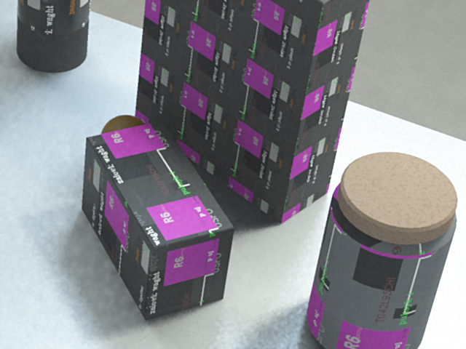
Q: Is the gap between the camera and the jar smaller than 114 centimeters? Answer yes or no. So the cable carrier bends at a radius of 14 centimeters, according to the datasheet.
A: Yes
